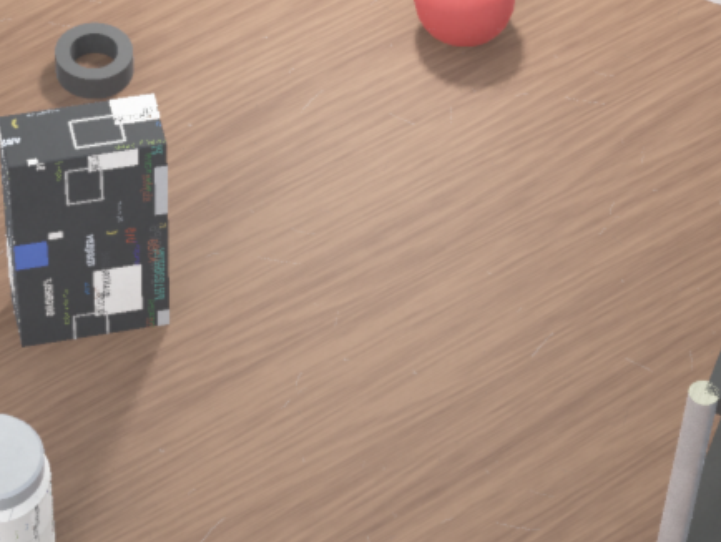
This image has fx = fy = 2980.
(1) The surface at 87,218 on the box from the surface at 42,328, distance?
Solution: approx. 0.3 ft
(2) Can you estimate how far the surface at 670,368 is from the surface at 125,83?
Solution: approx. 1.4 ft
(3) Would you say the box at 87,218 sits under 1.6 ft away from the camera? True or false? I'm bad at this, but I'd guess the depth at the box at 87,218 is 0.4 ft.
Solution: false
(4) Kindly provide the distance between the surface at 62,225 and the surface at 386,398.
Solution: approx. 0.7 ft
